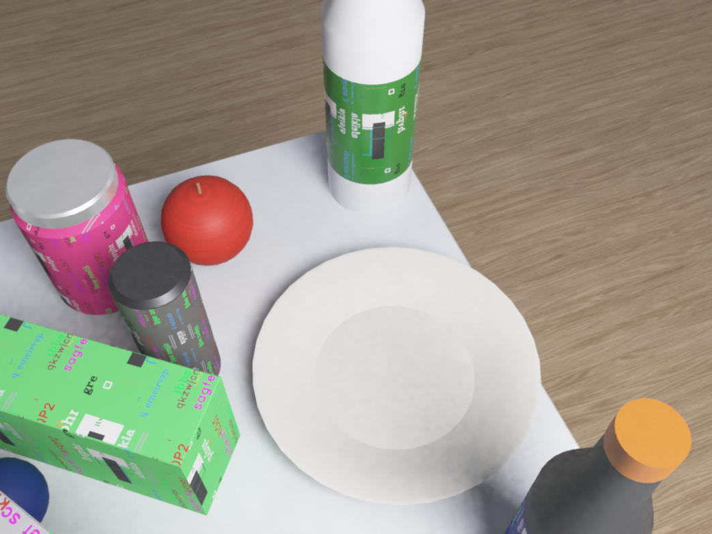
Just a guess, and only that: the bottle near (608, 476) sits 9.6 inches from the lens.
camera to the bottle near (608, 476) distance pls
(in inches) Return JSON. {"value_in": 12.5}
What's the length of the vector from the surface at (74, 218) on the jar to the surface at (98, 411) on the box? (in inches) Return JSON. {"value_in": 5.5}
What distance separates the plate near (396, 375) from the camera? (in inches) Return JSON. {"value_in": 22.3}
